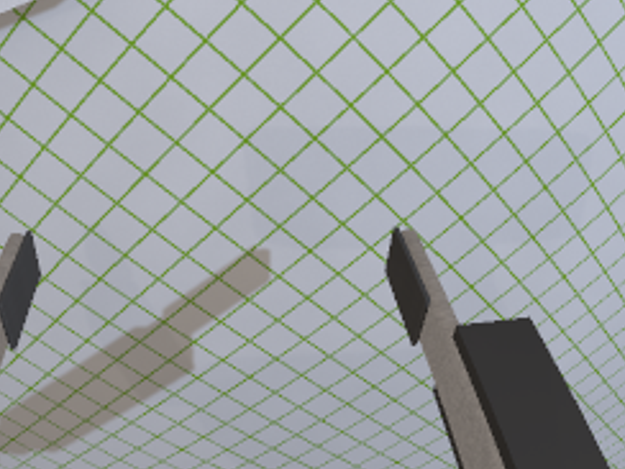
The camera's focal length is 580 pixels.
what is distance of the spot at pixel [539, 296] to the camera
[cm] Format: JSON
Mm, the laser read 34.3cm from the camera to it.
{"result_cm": 34.3}
